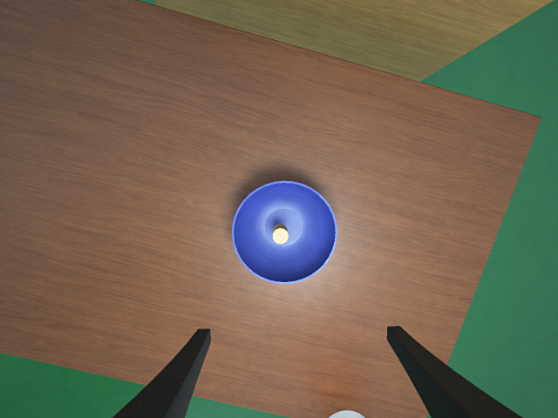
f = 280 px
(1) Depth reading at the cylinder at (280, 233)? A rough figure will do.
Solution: 43 cm
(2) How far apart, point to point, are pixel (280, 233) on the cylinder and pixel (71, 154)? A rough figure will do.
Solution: 36 cm
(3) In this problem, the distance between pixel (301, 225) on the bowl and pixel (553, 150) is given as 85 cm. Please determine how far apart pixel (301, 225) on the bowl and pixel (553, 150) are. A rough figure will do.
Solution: 85 cm
